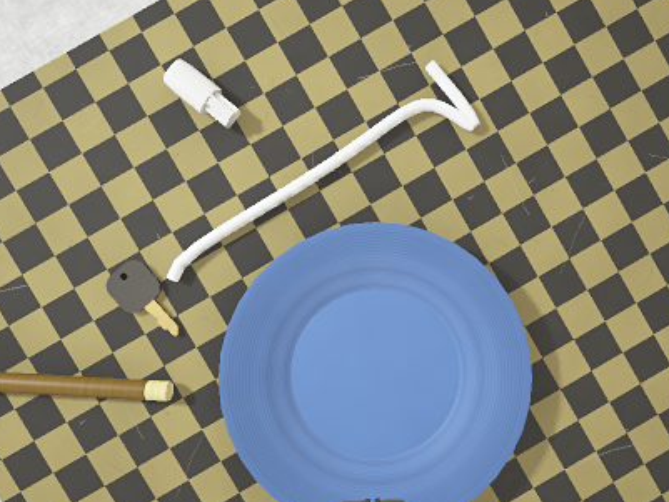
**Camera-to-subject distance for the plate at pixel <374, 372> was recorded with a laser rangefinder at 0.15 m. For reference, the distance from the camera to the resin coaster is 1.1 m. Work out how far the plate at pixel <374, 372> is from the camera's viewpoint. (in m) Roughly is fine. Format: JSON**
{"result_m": 0.15}

